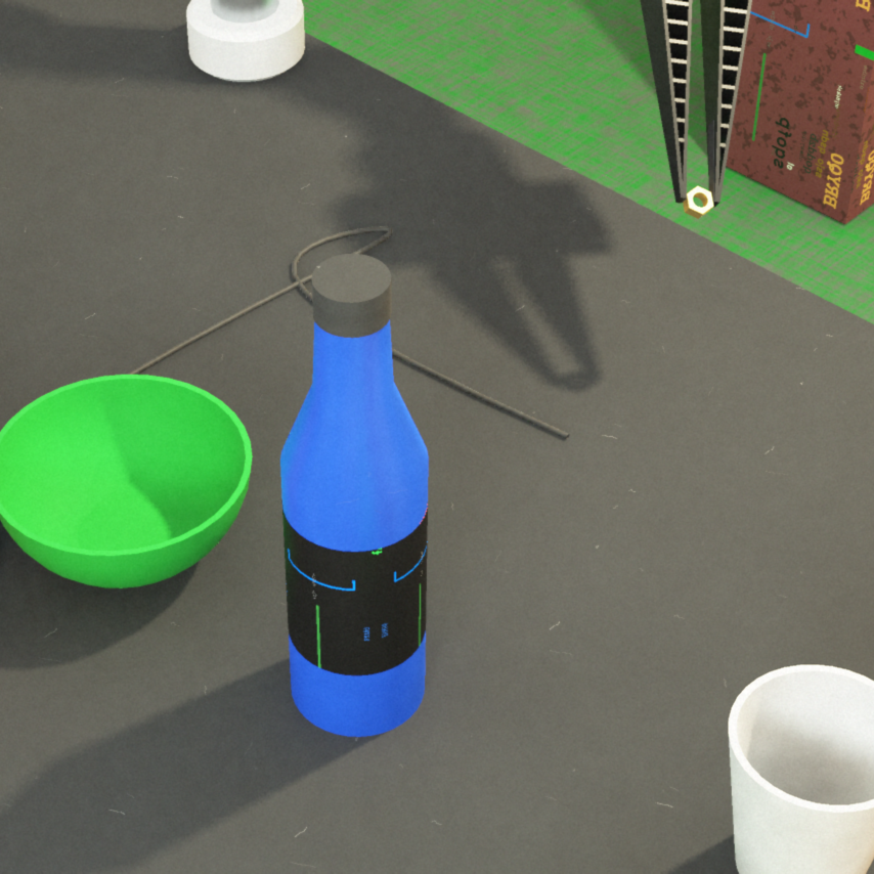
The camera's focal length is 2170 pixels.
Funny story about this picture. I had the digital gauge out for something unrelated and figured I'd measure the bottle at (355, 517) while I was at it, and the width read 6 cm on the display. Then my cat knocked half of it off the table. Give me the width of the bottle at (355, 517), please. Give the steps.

Actual size ≈ 6.0 cm (from the question)
No estimate is needed, so the answer is 6.0 cm.
